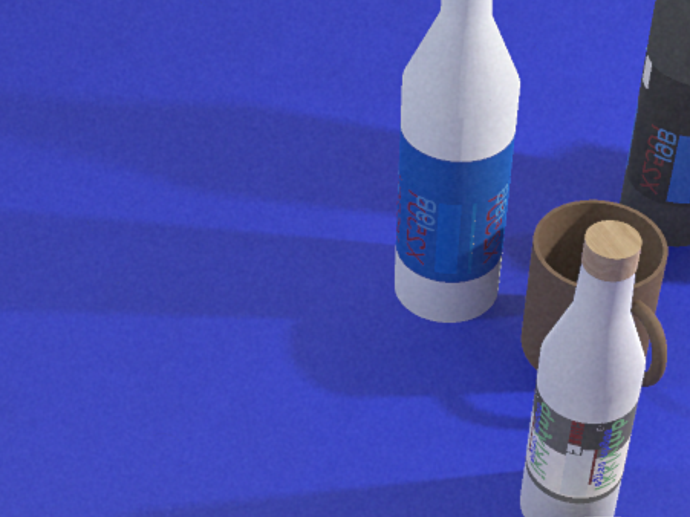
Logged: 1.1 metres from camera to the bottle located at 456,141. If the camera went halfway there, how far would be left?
0.55 metres
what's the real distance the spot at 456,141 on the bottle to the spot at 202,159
Roughly 0.35 metres
